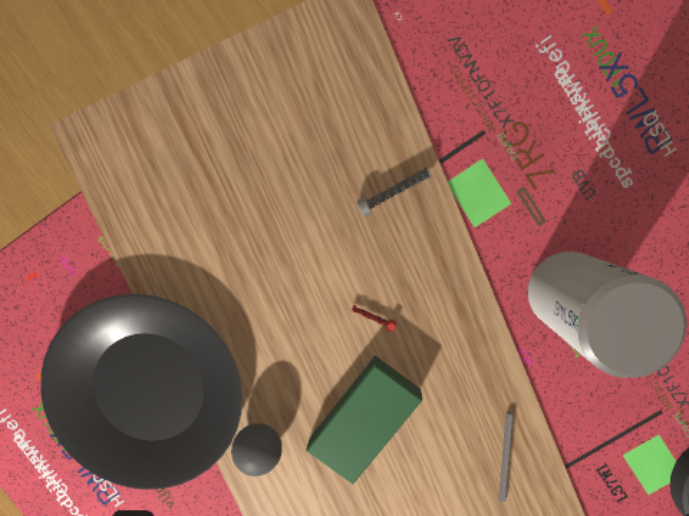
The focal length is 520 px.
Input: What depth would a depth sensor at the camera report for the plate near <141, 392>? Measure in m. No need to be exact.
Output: 0.47
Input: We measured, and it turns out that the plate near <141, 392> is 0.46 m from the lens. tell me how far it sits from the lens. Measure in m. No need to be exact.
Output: 0.46
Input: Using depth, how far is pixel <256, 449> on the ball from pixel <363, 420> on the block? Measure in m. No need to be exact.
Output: 0.09
